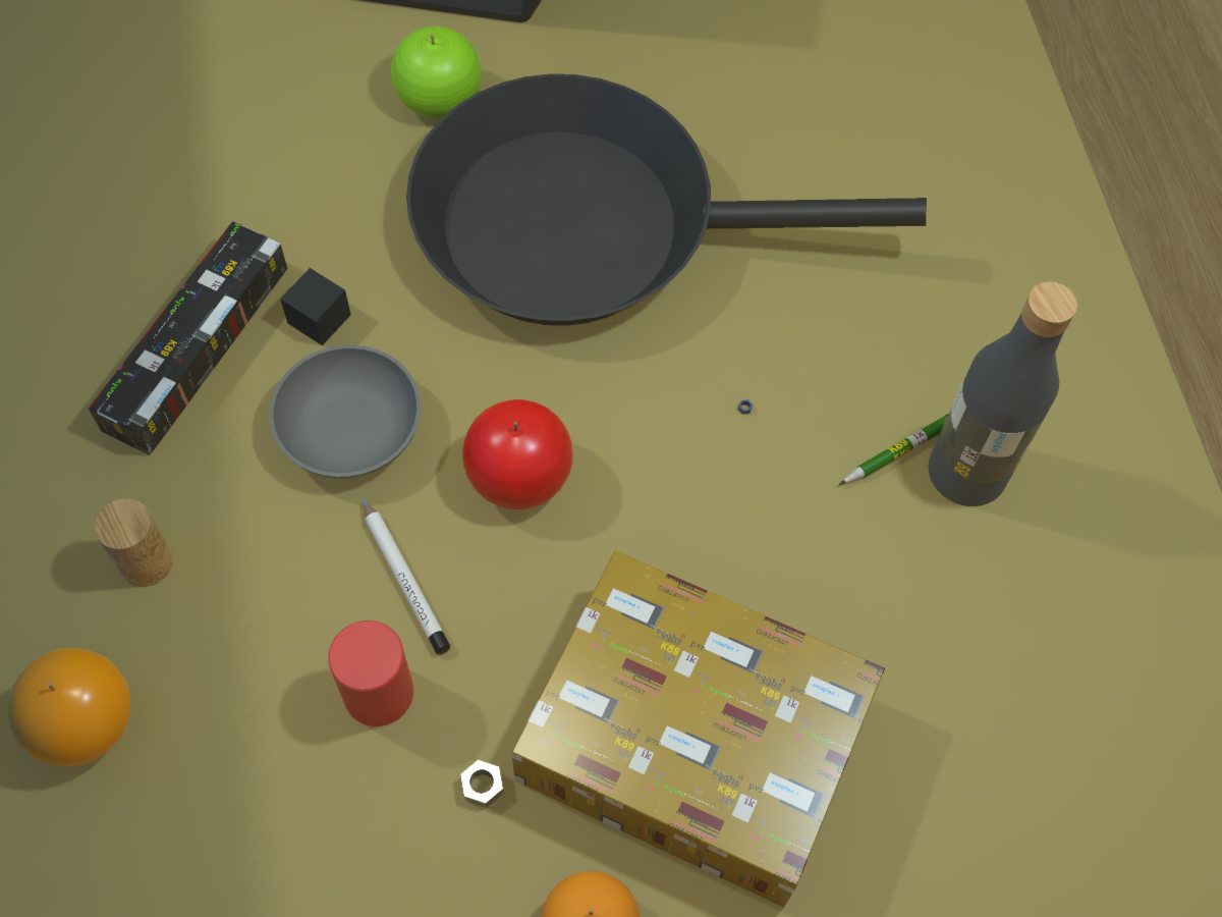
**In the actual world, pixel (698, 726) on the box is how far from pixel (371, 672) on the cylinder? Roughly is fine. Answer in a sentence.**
Between pixel (698, 726) on the box and pixel (371, 672) on the cylinder, the distance is 21 centimeters.

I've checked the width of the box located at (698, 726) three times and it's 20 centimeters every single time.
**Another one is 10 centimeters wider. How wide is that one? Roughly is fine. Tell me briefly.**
That comes to 30 centimeters.

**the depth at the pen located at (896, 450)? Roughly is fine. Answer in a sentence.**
The distance between the lens and the pen located at (896, 450) is 118 centimeters.

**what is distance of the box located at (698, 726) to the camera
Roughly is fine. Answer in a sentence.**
The camera depth at the box located at (698, 726) is 102 centimeters.

